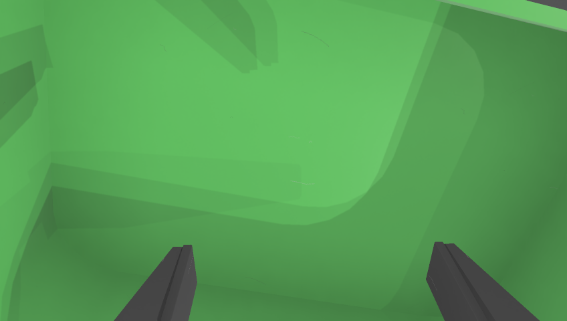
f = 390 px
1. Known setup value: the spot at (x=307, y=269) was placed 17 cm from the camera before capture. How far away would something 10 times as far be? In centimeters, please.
That would be 170 cm.
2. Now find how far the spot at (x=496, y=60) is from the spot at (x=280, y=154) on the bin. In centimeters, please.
The spot at (x=280, y=154) on the bin and the spot at (x=496, y=60) are 8 cm apart.
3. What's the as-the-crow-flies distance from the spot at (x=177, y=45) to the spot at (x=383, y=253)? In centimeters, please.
Straight-line distance, the spot at (x=177, y=45) to the spot at (x=383, y=253): 11.6 cm.
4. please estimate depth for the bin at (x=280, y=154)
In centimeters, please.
The camera depth at the bin at (x=280, y=154) is 14.5 cm.
